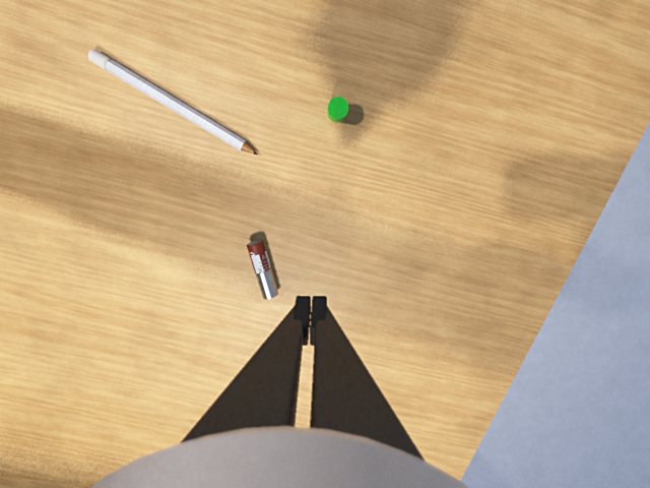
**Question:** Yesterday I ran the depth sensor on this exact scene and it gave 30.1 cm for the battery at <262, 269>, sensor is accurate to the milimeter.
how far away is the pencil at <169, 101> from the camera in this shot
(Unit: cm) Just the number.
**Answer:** 26.3

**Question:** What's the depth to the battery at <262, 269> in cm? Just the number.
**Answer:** 30.1

